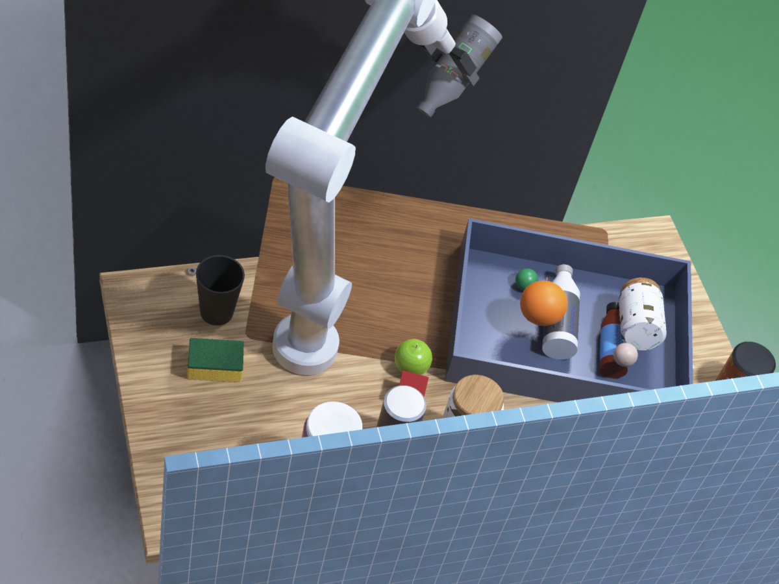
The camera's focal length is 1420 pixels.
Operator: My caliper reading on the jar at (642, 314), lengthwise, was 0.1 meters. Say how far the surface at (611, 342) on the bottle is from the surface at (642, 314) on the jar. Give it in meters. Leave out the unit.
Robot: 0.06
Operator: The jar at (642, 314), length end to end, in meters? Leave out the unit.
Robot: 0.1
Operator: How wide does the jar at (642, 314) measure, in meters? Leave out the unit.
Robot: 0.06
